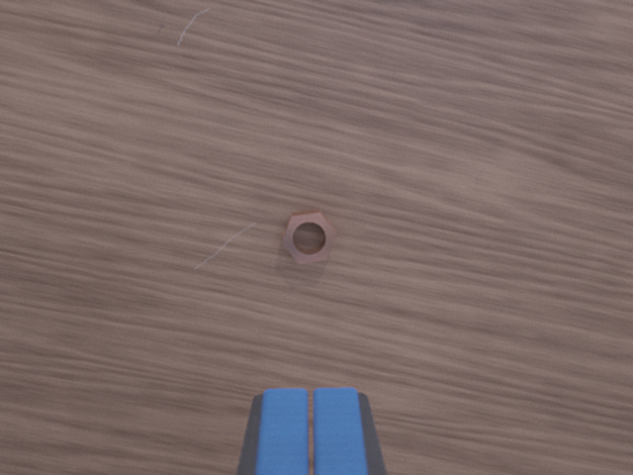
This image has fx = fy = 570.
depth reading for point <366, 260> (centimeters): 19.8
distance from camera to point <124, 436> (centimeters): 20.9
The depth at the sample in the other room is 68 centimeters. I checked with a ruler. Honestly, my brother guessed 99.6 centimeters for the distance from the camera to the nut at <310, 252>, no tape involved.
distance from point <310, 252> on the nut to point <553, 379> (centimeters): 10.3
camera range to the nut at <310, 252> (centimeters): 19.1
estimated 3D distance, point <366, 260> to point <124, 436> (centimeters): 10.9
